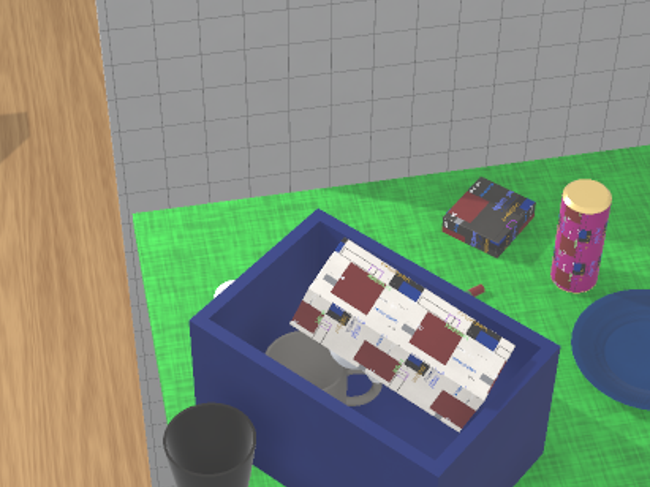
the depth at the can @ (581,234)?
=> 6 feet
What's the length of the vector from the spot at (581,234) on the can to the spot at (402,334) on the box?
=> 1.1 feet
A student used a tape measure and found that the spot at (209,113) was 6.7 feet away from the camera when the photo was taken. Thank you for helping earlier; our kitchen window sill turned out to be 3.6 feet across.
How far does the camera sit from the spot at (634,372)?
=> 6 feet
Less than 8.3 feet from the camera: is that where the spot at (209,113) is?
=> Yes
